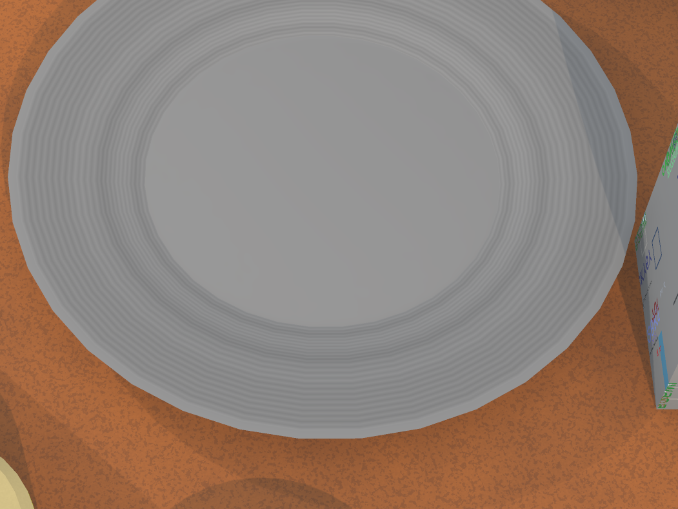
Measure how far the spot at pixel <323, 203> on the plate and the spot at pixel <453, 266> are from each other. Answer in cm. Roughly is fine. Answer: 6
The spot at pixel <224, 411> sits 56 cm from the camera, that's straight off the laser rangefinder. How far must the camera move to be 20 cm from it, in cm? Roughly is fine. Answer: 36
